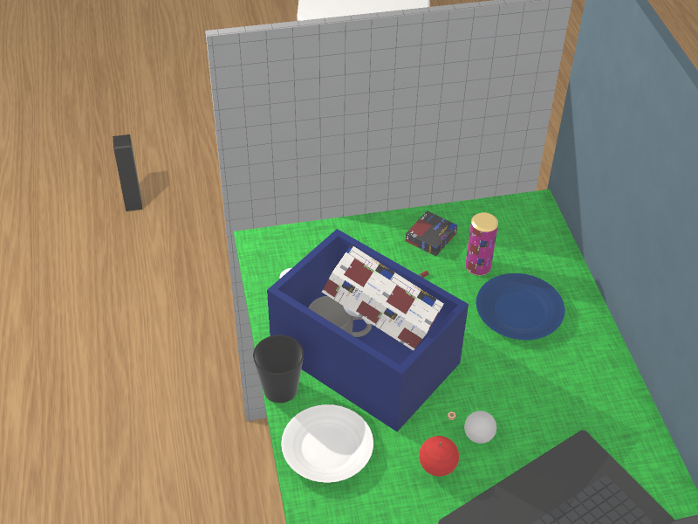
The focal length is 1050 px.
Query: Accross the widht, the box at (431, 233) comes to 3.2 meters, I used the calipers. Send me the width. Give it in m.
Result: 3.2 meters can't be right. It looks like about 0.08 meters.
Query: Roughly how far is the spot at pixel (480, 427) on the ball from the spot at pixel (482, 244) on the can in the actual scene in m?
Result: approximately 0.41 meters
